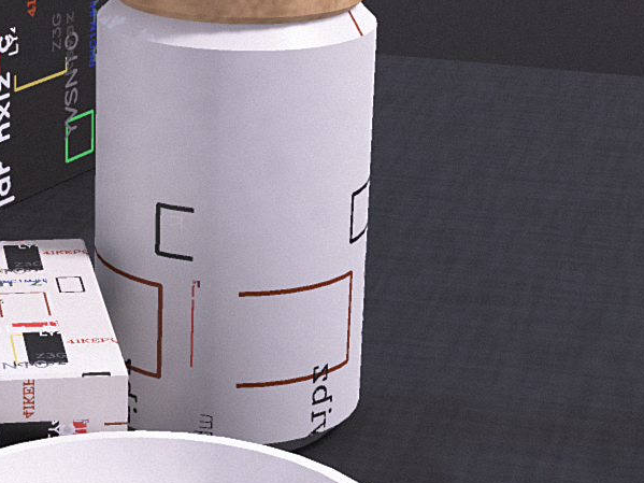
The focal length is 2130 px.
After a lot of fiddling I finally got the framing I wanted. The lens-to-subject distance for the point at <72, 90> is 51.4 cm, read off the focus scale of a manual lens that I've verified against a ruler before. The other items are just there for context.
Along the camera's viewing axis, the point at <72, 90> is 51.4 cm out.
